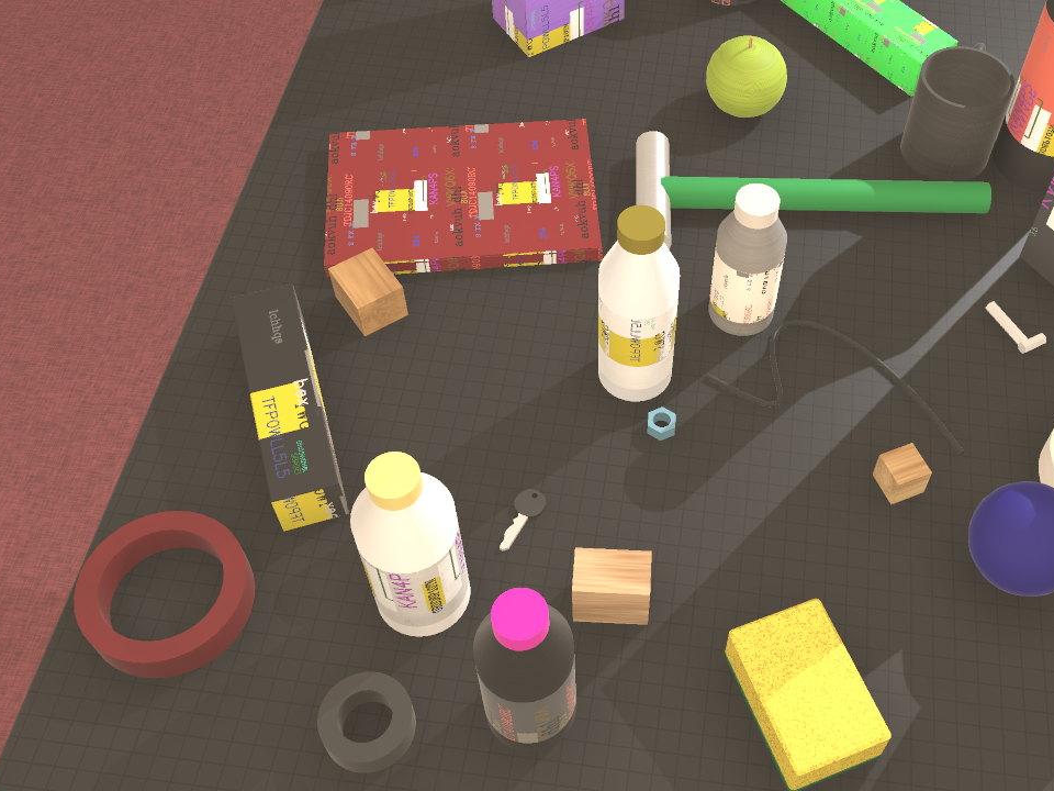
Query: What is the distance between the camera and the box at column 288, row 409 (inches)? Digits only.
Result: 32.2
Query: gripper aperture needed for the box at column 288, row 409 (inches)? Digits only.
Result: 1.8
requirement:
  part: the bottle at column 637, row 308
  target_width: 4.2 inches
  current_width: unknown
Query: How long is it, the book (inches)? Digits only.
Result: 8.2
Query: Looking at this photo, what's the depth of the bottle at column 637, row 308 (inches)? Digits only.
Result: 31.2
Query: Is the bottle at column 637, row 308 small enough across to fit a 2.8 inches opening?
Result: Yes
